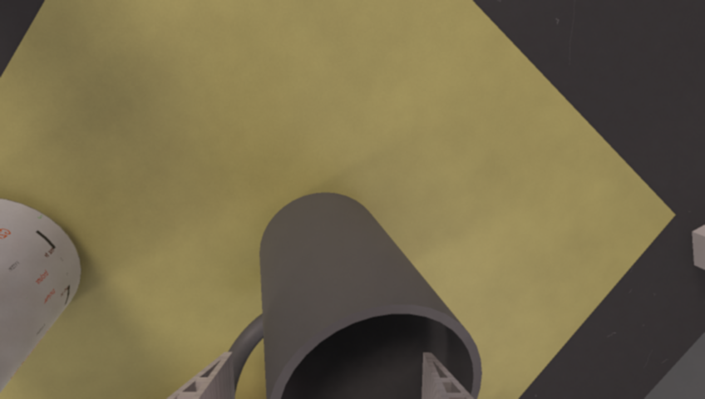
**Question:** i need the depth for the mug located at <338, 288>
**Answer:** 12.1 centimetres from the camera.

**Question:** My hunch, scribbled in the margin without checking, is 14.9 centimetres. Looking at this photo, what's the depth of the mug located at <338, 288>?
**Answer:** About 12.1 centimetres.

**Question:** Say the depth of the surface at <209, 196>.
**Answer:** Depth: 19.5 centimetres.

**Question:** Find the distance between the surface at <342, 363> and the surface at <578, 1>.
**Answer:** About 22 centimetres.

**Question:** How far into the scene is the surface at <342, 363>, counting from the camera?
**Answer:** It's about 17.9 centimetres away.

